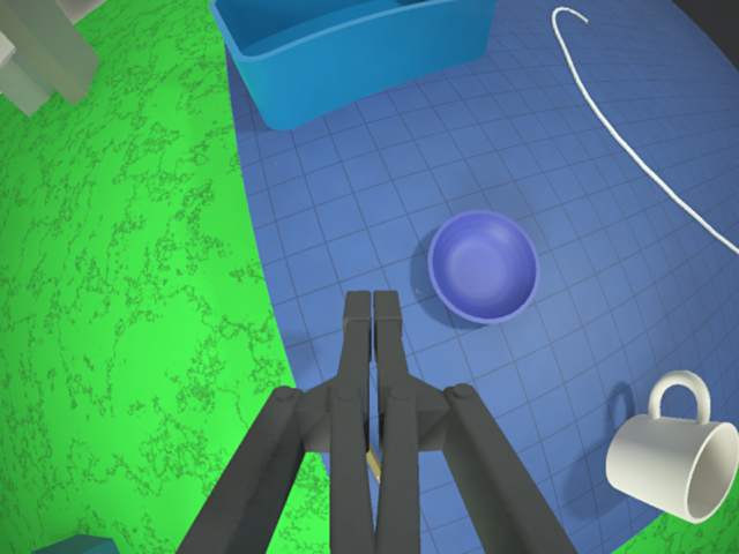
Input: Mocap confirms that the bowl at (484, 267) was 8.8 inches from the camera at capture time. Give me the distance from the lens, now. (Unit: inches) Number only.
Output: 8.8
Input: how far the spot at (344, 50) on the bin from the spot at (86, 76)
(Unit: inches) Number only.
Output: 96.4
